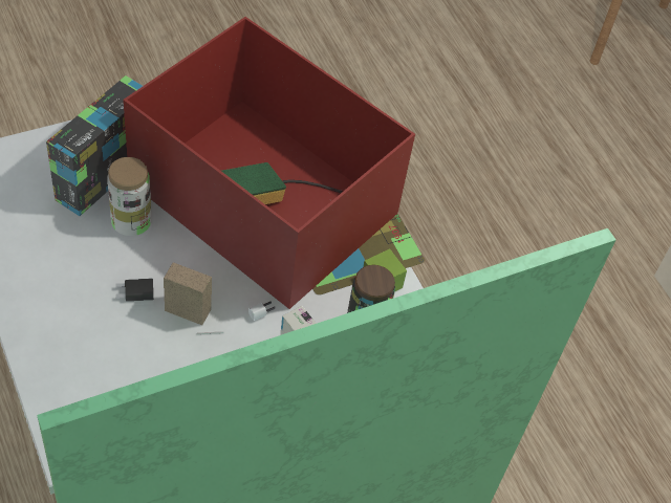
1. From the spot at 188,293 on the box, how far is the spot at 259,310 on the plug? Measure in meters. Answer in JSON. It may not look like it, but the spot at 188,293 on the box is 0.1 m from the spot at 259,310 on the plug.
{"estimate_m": 0.1}
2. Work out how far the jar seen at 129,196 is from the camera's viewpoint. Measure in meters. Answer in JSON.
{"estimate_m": 1.5}
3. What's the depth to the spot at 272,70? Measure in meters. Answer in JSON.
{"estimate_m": 1.63}
